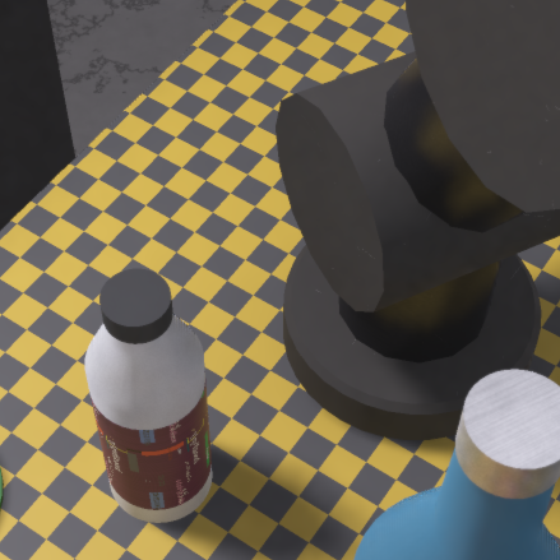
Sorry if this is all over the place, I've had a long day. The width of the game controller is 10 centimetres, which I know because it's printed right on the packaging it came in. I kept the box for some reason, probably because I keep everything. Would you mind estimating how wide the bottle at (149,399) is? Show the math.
Distance ~ 55.8 cm
Opposite edges: (93, 406), (206, 384)
Size in the image = sqrt((206 - 93)**2 + (406 - 384)**2) = 115 px
Focal length ~ 1240 px
True size = distance * size in the image / focal length = 55.8 * 115 / 1240 = 5.2 cm
